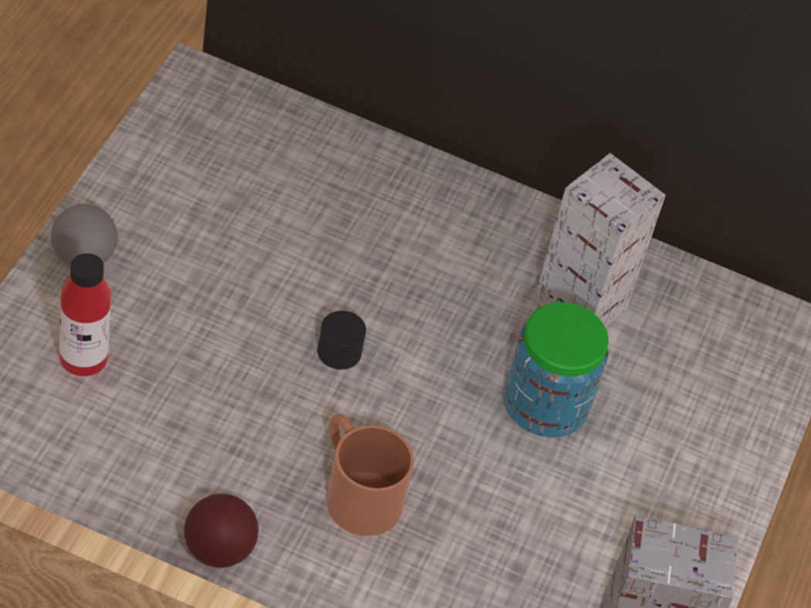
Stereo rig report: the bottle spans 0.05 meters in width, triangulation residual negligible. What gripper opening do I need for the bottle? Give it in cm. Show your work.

Physical size ≈ 5.0 cm (as stated)
There's nothing to calculate: the width is 5.0 cm.
